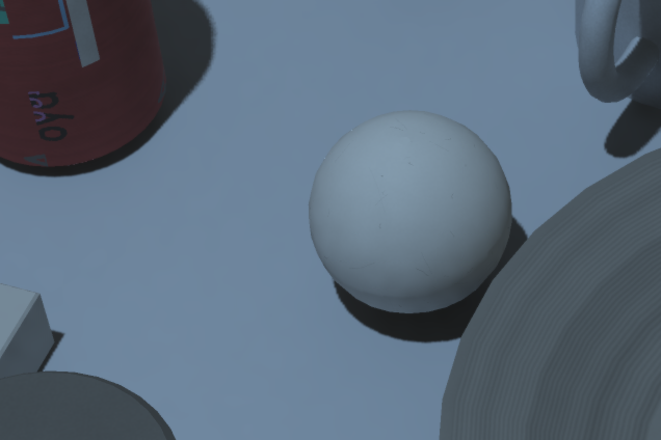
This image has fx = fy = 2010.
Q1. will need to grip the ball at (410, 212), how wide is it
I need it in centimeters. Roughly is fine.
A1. 6 centimeters.

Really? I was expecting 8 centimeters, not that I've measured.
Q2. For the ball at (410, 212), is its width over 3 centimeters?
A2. Yes.

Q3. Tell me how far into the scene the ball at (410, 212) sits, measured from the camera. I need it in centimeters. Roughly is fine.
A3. 53 centimeters.

